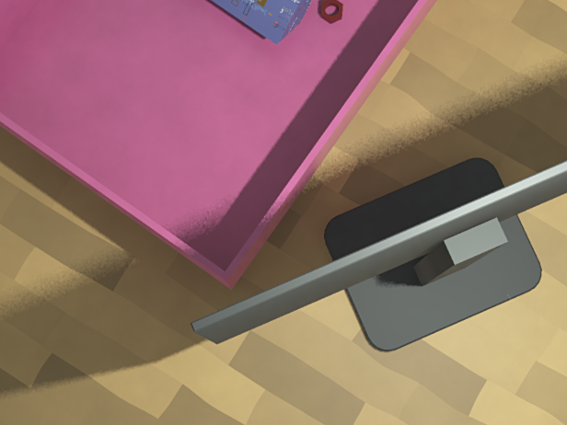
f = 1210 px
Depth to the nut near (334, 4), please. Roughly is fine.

145 cm

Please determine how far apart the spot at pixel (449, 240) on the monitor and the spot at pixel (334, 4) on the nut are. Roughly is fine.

43 cm

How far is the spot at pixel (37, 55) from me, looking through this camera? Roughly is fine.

145 cm

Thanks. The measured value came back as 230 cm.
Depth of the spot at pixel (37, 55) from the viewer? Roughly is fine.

230 cm

